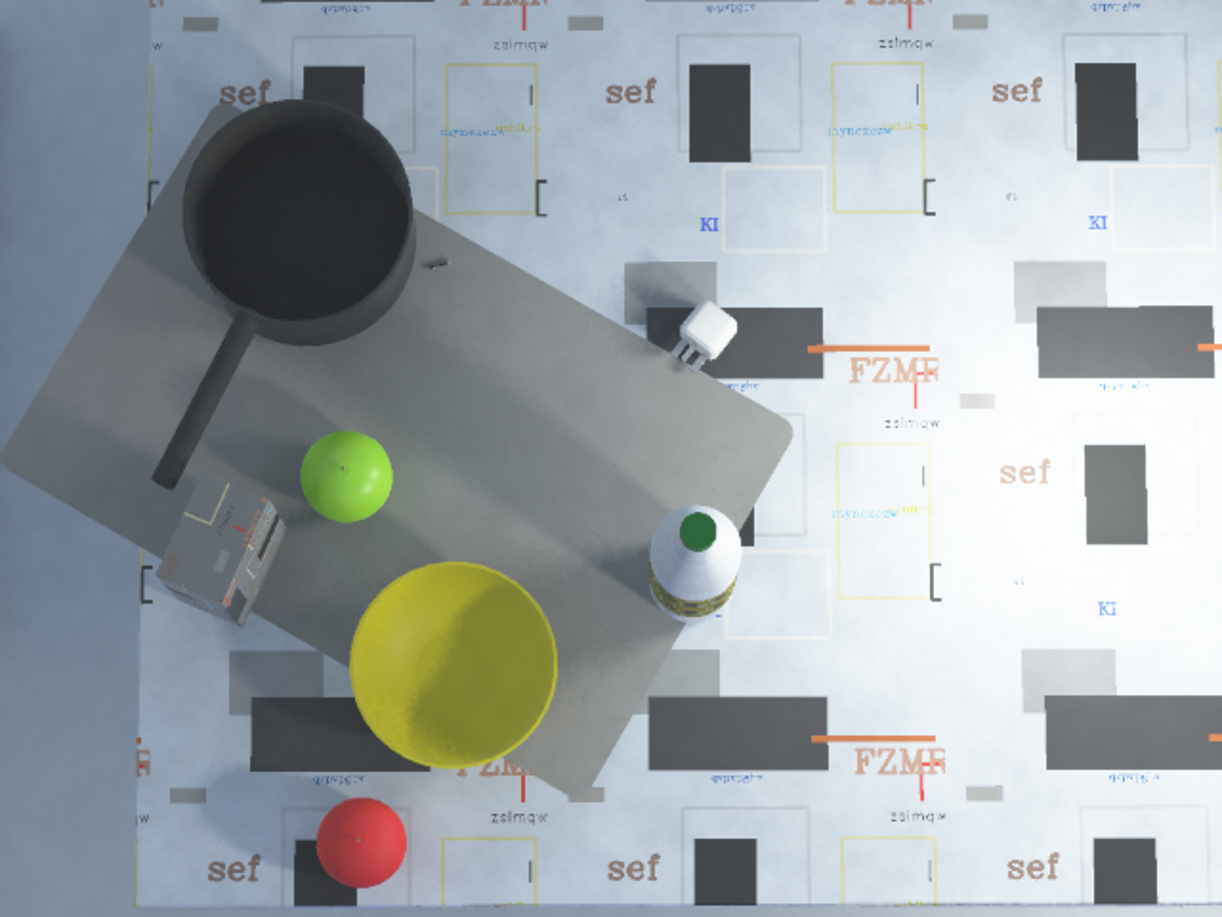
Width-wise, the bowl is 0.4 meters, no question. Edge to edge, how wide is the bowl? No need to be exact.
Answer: 0.4 meters
